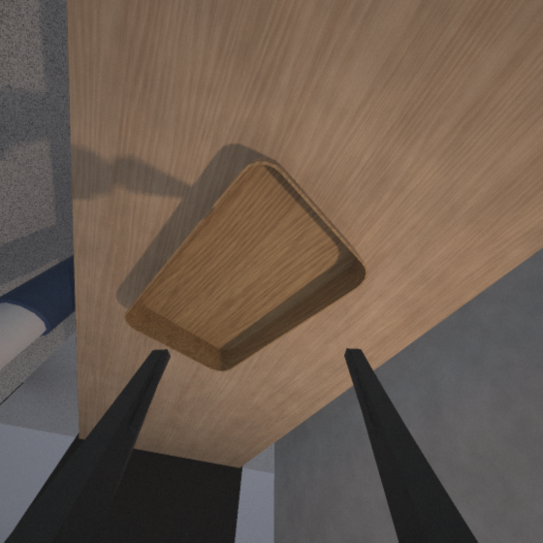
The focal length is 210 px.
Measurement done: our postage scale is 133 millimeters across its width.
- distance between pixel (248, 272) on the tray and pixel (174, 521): 900 millimeters.
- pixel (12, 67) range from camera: 370 millimeters.
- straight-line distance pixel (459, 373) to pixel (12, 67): 1051 millimeters.
